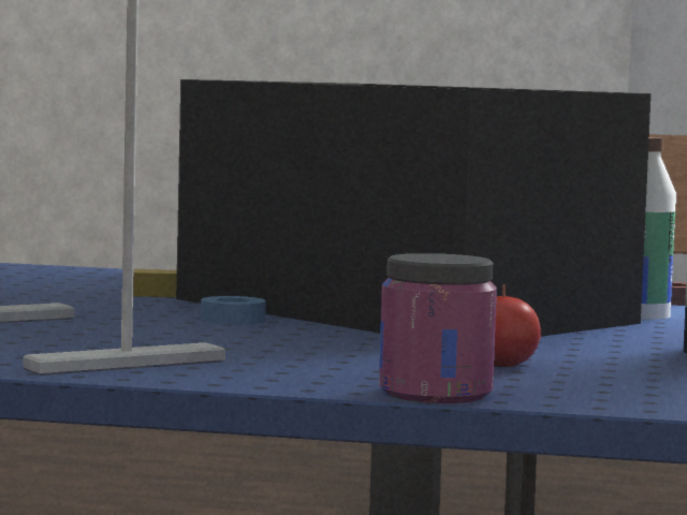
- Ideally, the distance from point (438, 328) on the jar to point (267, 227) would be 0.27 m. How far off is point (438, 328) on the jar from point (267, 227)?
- roughly 0.48 m
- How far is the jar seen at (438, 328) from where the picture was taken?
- roughly 1.3 m
